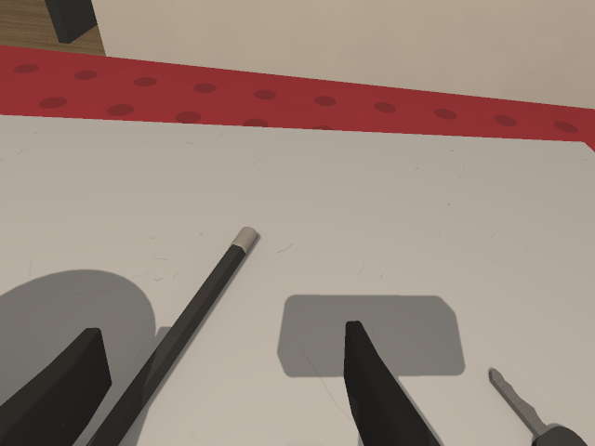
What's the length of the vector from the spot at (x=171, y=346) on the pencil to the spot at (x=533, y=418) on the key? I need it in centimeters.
14 cm.
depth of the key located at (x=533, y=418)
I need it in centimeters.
14.3 cm.
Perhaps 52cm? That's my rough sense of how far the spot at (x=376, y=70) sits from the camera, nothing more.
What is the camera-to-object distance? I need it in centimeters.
57 cm.
